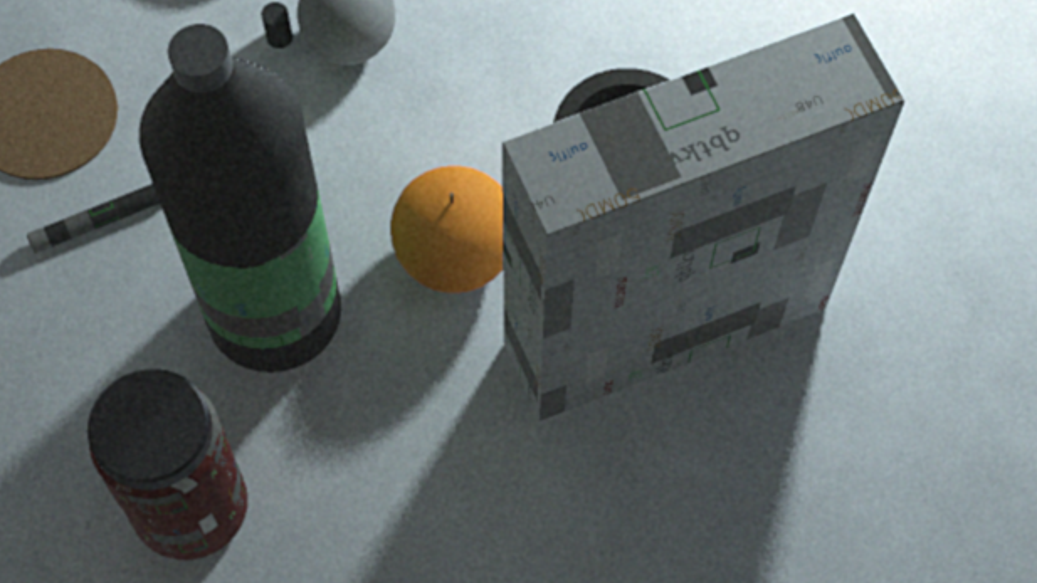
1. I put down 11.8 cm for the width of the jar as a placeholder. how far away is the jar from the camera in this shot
I'd estimate 99.4 cm.
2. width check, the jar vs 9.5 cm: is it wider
Nope
